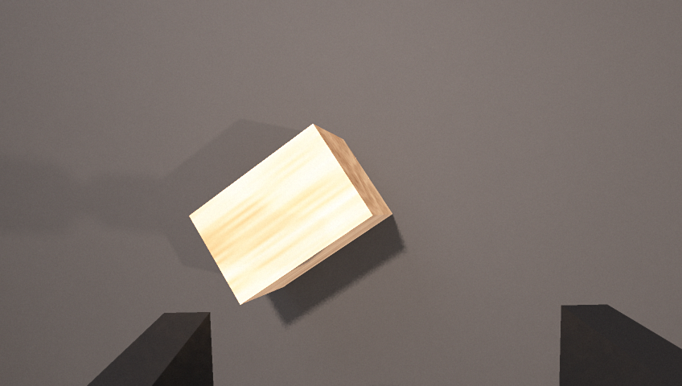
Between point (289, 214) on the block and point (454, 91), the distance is 11.3 cm.
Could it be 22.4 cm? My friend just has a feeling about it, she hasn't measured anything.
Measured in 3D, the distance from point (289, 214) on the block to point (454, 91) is 11.3 cm.
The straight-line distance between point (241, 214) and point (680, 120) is 21.7 cm.
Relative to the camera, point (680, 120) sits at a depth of 23.8 cm.
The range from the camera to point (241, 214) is 23.8 cm.
